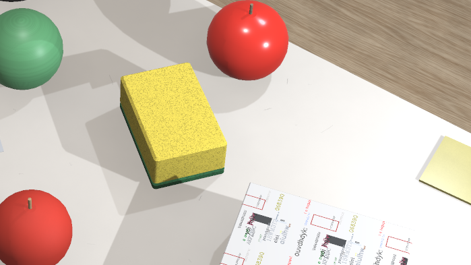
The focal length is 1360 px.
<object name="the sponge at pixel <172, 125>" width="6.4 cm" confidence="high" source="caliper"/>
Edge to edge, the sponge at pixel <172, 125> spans 6.4 cm.
